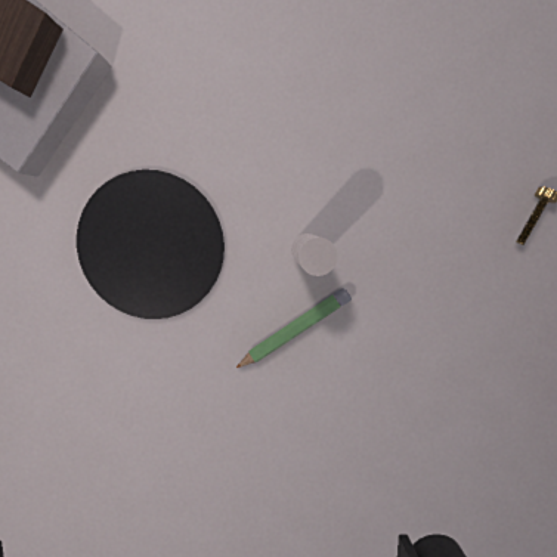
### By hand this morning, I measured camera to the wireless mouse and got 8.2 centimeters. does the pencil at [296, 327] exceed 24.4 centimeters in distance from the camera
yes

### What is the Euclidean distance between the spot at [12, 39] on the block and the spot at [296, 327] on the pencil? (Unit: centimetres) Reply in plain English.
Around 23.4 centimeters, point to point.

